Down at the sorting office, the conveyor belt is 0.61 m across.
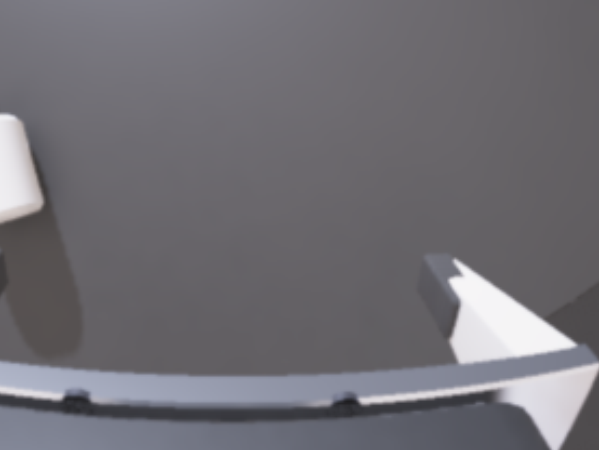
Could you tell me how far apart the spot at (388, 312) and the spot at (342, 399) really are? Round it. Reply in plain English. Around 0.15 m, point to point.
